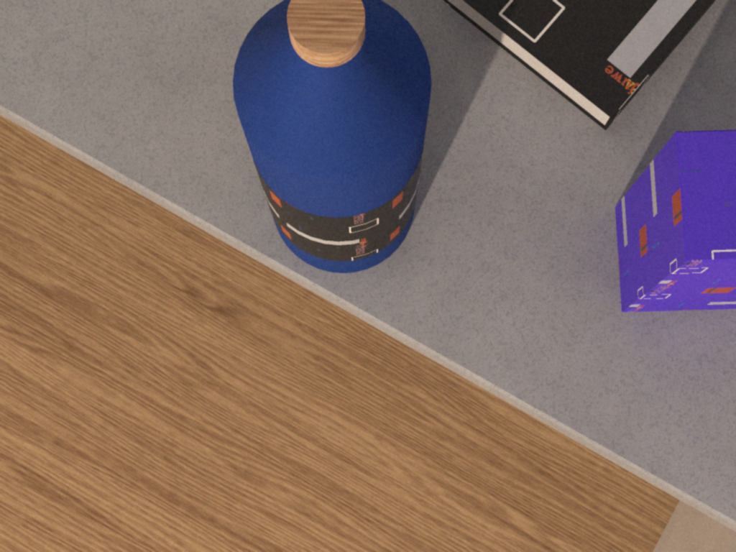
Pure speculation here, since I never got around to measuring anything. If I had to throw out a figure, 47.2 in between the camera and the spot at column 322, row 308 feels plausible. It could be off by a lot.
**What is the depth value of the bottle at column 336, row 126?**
Estimated at 21.5 in.

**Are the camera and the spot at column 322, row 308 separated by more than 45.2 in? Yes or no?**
yes

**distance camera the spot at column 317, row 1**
Close to 19.8 in.

